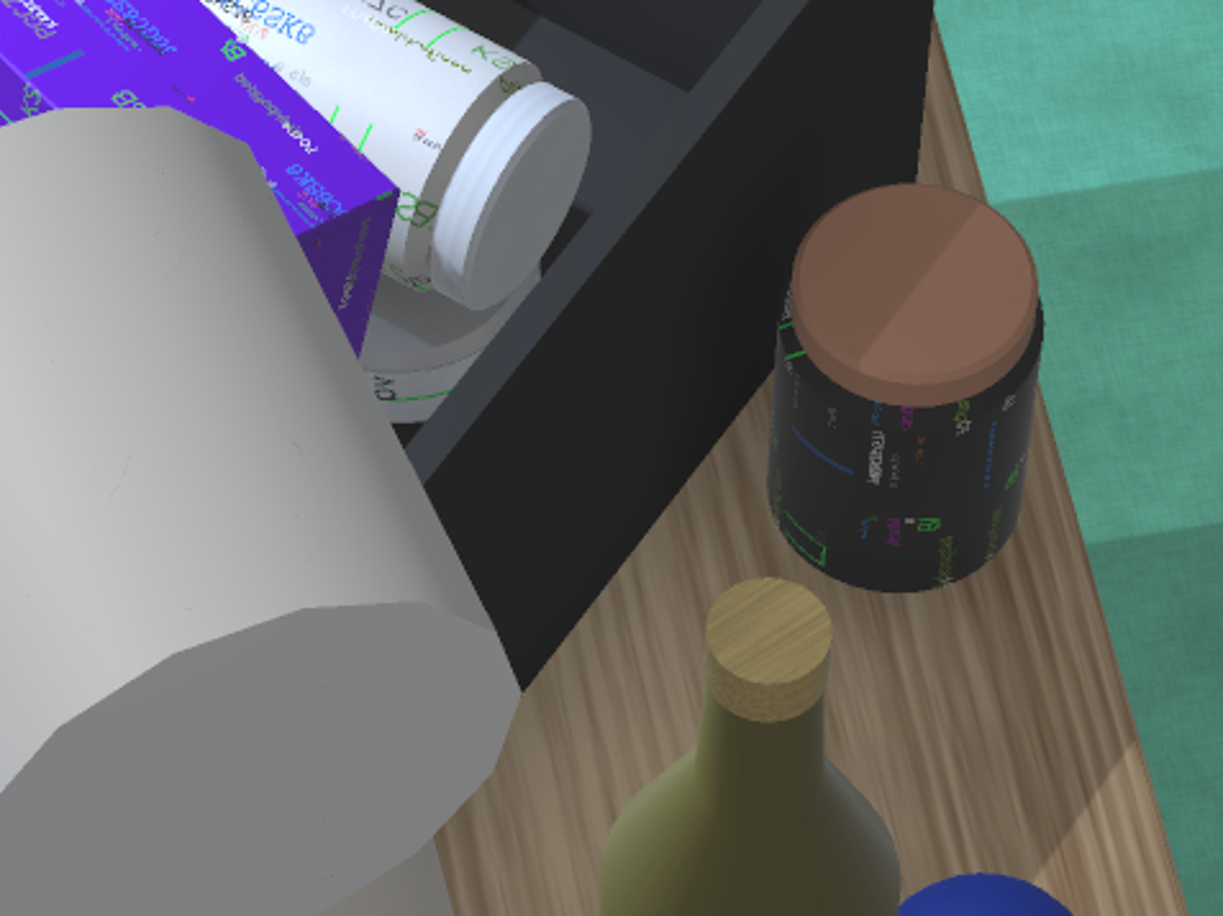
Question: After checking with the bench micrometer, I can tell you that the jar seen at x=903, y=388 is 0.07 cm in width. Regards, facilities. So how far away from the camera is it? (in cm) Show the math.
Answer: 0.07 cm can't be right, so I'll go by the picture.
True span ~ 7.4 cm
Edges: (774, 374), (1034, 403)
Apparent span = sqrt((1034 - 774)**2 + (403 - 374)**2) = 262 px
Focal length ~ 6640 px
Depth = focal length * true span / apparent span = 6640 * 7.4 / 262 = 187.5 cm
